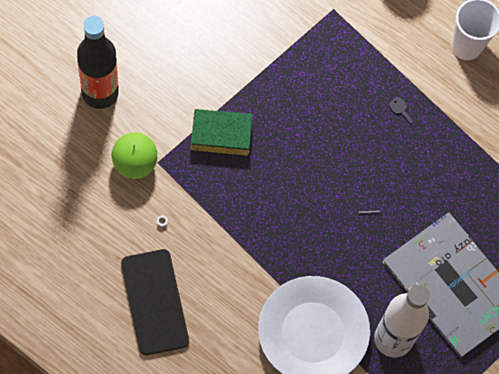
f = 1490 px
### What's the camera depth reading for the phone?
2.28m

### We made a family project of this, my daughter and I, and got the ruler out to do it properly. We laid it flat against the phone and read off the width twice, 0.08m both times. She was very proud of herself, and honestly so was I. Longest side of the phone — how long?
0.17m

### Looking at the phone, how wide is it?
0.08m

